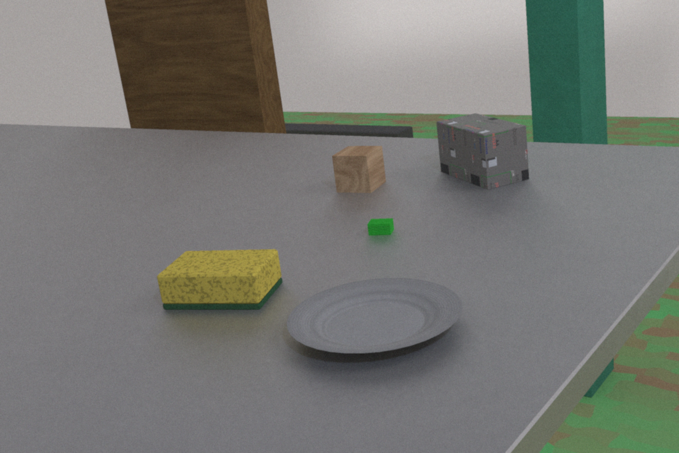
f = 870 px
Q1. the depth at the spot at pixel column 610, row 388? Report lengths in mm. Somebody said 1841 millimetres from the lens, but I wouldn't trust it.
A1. 2414

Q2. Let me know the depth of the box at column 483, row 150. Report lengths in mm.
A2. 1110

